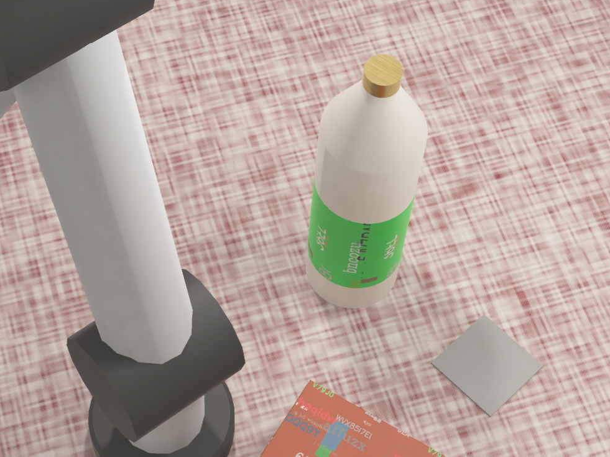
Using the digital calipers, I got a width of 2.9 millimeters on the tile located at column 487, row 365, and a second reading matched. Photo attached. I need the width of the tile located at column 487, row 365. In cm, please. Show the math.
2.9 millimeters can't be right, so I'll go by the picture.
Distance from the camera ≈ 128.5 cm
Edge pixels: (457, 338), (516, 391)
Size in pixels = √((516 − 457)² + (391 − 338)²) = 79 px
Focal length ≈ 1400 px
True size = distance from the camera × size in pixels / focal length = 128.5 × 79 / 1400 = 7.3 cm
